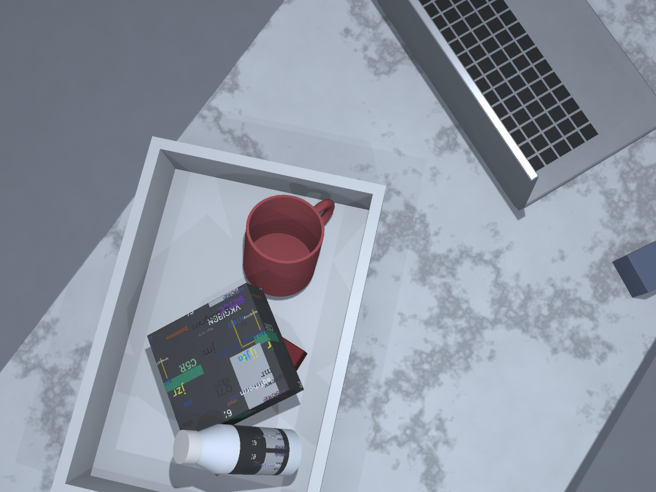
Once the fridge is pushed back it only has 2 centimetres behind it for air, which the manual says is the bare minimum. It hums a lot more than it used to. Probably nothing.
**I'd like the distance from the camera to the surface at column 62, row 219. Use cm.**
~170.8 centimetres.

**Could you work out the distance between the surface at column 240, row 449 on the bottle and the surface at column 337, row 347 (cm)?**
~18.6 centimetres.

